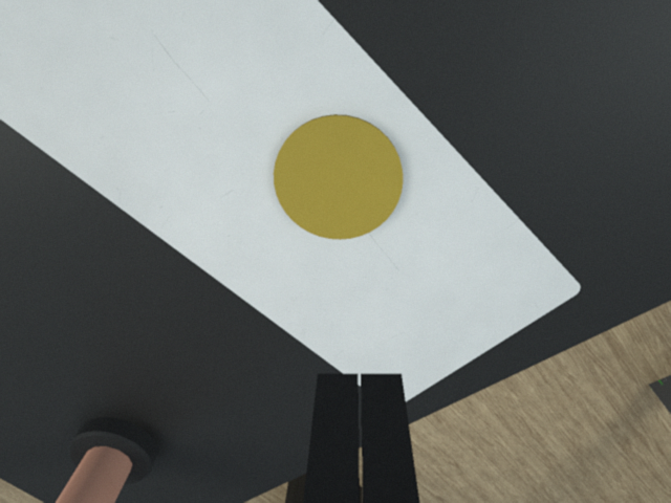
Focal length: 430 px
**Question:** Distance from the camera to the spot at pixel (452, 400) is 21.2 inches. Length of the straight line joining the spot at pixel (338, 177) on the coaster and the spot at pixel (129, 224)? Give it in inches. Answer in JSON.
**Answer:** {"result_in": 8.8}

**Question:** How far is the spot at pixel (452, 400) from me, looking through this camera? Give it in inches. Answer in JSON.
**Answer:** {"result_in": 21.2}

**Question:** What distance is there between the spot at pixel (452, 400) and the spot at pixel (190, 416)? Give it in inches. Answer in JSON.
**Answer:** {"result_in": 13.8}

